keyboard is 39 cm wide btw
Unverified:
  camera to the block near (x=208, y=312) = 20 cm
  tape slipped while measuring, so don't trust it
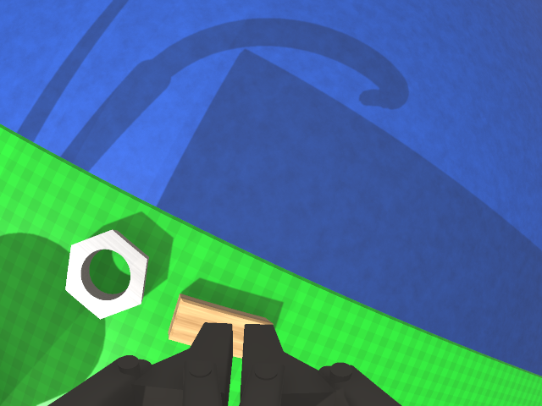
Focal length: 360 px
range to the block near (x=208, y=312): 17.3 cm
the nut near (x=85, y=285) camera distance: 15.9 cm
